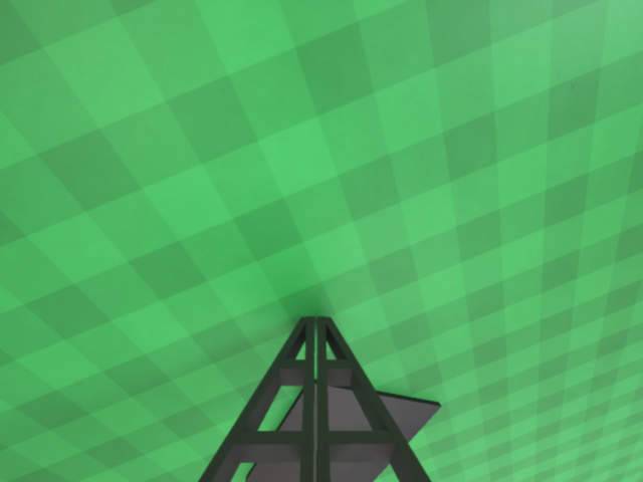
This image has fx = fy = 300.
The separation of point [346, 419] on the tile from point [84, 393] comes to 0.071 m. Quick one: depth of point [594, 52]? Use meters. 0.057 m
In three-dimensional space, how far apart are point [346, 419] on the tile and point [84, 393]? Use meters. 0.071 m
